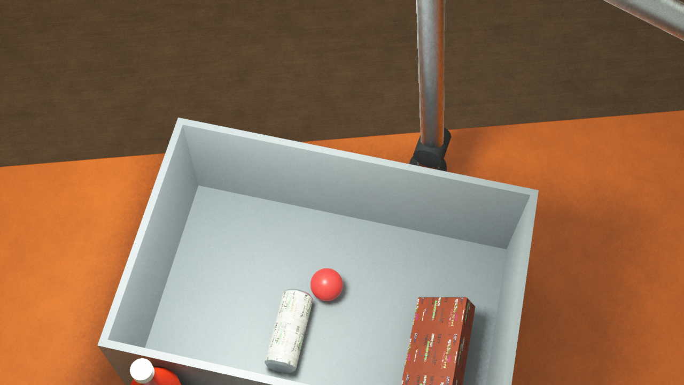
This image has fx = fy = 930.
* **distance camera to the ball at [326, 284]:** 1.58 meters
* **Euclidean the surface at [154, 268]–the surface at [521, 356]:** 0.64 meters
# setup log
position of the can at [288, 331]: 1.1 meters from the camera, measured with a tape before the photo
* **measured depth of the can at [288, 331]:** 1.1 meters
